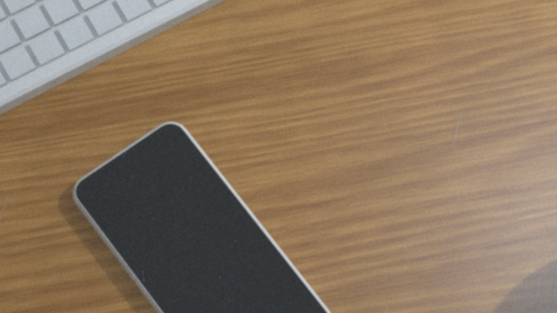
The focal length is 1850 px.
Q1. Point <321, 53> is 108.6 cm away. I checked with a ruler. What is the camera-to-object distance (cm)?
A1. 108.6

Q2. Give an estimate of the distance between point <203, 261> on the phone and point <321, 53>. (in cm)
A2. 14.8

